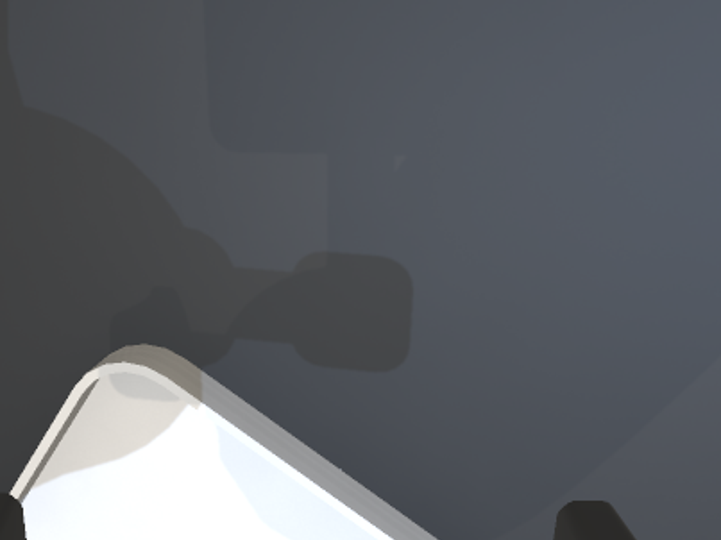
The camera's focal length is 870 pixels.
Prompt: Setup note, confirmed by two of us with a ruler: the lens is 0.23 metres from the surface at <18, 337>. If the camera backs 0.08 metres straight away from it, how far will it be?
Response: 0.31 metres

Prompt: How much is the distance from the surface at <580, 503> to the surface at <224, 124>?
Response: about 0.128 metres

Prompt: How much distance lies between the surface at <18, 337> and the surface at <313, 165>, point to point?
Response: about 0.095 metres

